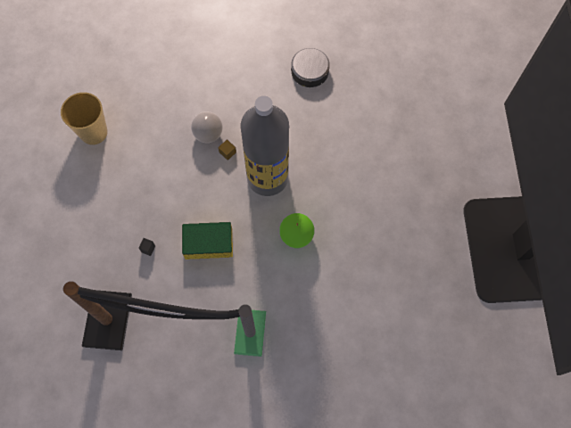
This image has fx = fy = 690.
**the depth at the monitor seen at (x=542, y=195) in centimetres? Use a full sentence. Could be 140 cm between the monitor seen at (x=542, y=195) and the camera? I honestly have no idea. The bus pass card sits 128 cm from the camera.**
The distance between the lens and the monitor seen at (x=542, y=195) is 122 cm.

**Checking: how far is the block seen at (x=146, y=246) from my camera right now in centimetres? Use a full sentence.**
Measured from the camera, the block seen at (x=146, y=246) is 137 cm away.

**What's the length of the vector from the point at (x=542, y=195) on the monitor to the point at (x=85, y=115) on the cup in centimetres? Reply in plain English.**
Straight-line distance, the point at (x=542, y=195) on the monitor to the point at (x=85, y=115) on the cup: 94 cm.

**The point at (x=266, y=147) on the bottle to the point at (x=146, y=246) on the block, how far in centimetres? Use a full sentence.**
The straight-line distance between the point at (x=266, y=147) on the bottle and the point at (x=146, y=246) on the block is 34 cm.

